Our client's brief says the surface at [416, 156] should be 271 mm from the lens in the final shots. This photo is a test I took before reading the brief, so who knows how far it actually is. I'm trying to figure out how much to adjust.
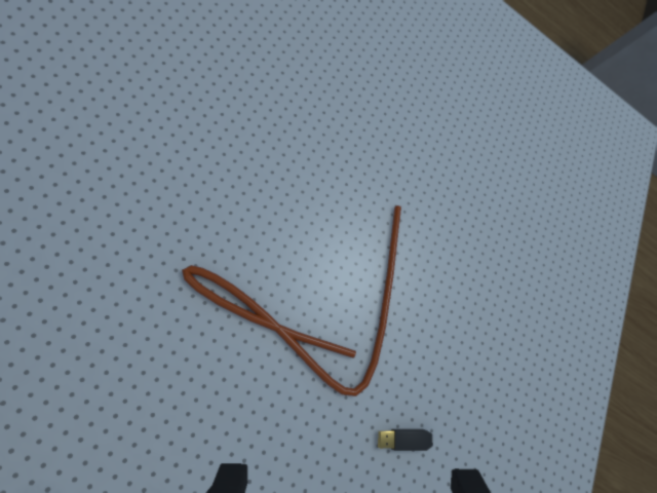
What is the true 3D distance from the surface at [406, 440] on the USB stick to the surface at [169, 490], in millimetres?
~173 mm
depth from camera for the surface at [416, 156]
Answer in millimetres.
~410 mm
